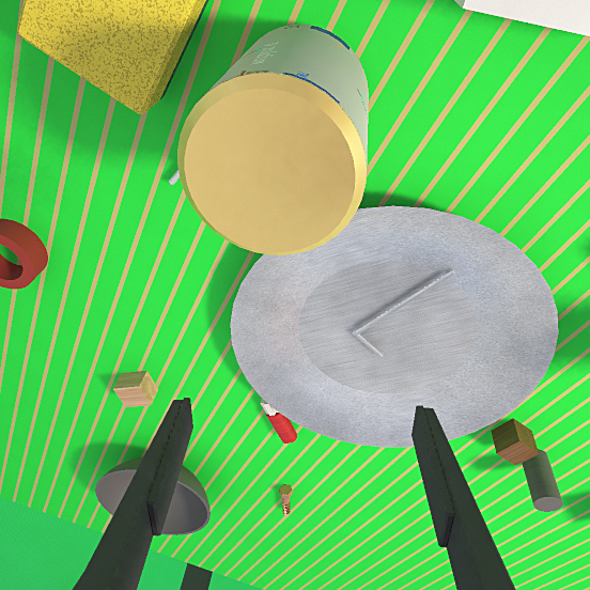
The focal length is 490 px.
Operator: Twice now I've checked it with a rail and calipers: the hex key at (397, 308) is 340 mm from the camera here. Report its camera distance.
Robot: 340 mm
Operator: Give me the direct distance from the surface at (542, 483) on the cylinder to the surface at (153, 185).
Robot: 375 mm
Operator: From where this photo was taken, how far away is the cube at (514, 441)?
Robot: 390 mm
